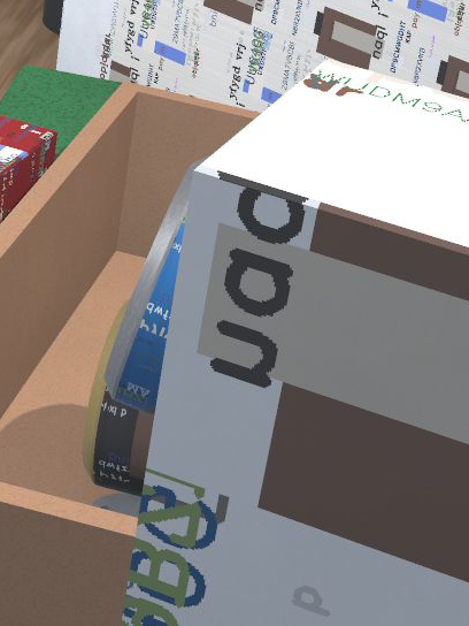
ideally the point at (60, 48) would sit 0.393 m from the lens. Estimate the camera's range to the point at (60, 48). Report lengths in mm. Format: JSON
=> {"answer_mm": 878}
